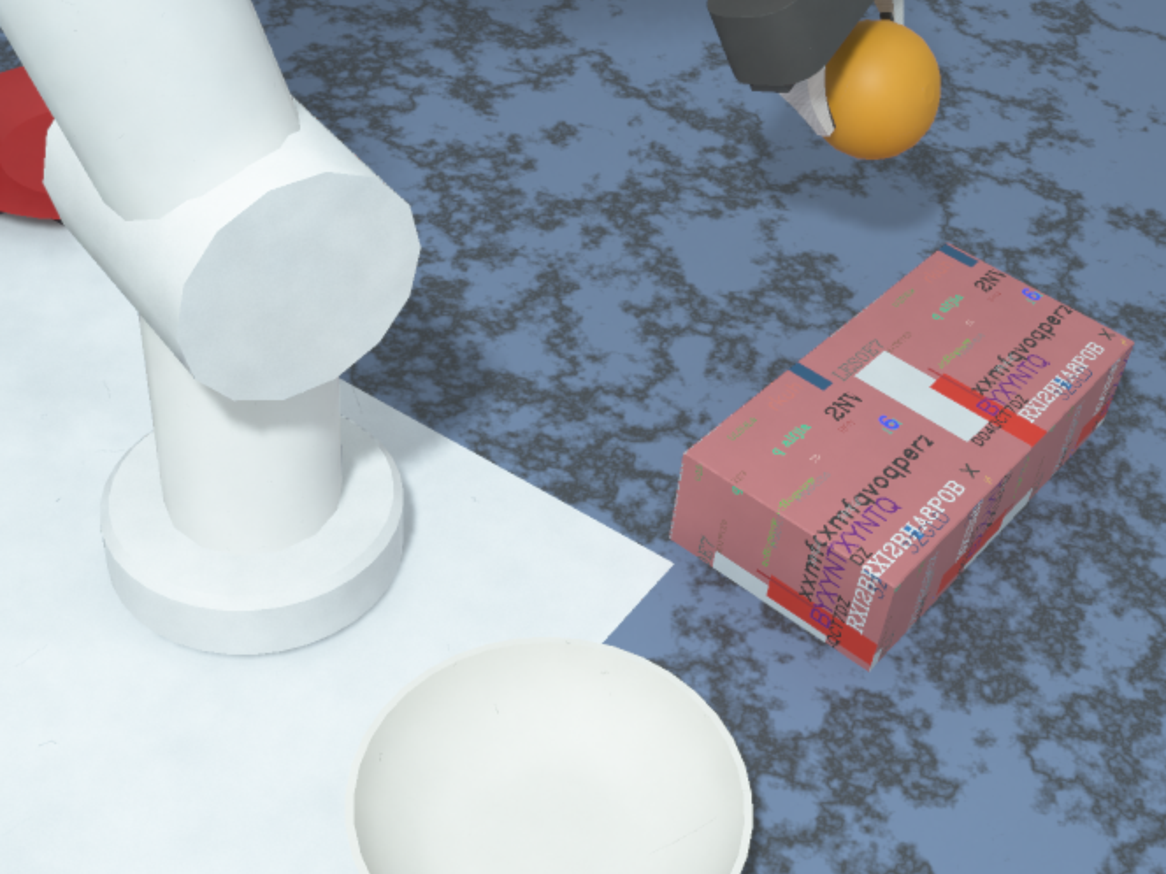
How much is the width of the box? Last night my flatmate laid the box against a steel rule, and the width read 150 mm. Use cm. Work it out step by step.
Physical span = 15.0 cm (your figure)
Answer: 15.0 cm
